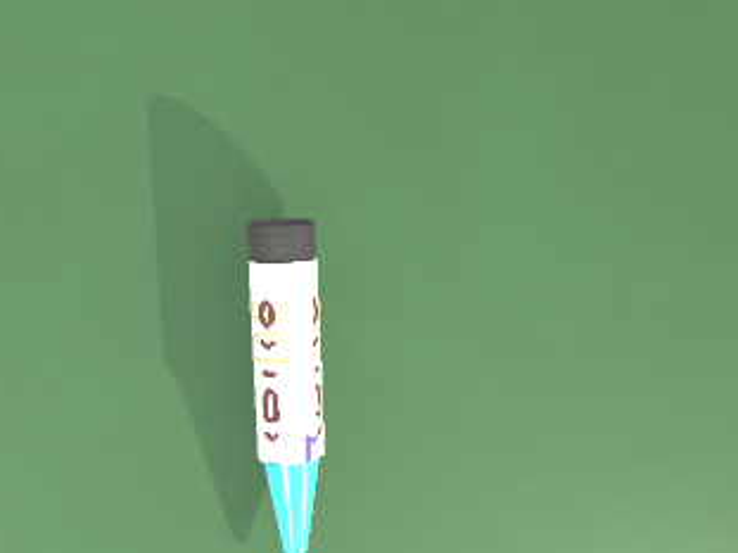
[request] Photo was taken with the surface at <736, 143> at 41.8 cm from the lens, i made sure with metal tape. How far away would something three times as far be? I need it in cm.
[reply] That comes to 125.4 cm.
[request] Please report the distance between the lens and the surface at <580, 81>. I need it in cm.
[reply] In camera coordinates, the surface at <580, 81> has a depth of 39.6 cm.
